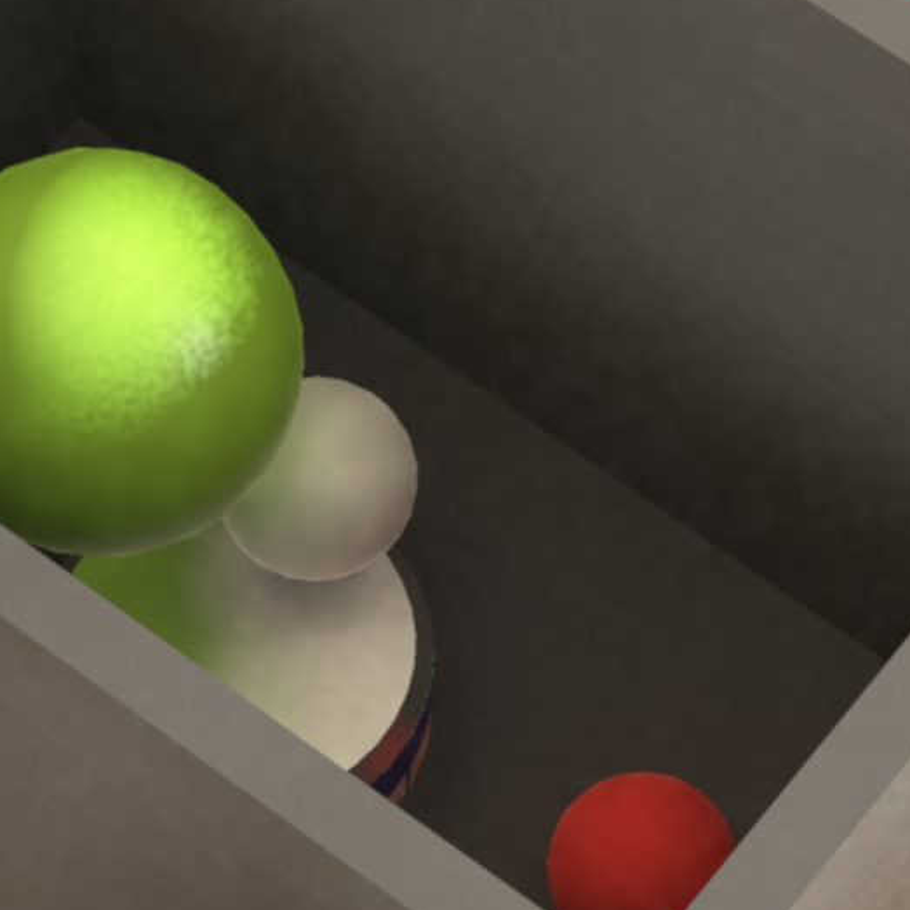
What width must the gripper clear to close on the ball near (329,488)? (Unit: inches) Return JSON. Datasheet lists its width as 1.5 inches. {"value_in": 1.5}
